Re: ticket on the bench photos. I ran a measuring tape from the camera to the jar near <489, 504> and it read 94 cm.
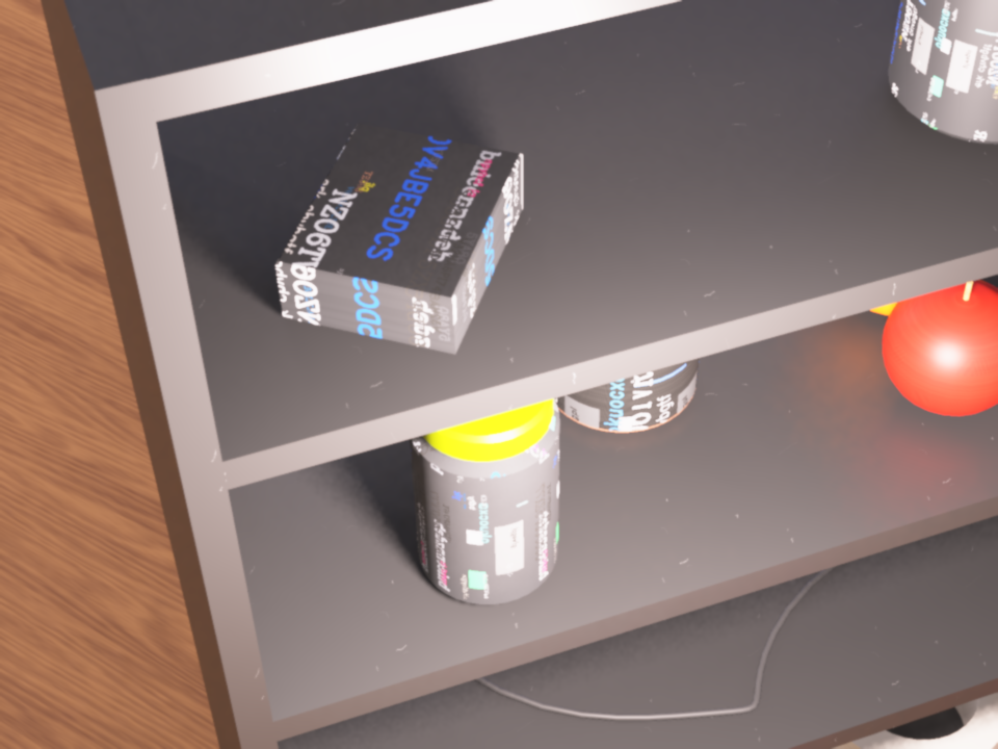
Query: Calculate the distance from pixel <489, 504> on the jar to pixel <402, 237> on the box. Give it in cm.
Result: about 16.3 cm
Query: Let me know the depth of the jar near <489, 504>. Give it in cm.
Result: 94 cm
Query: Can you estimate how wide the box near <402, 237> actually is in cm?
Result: about 9.7 cm
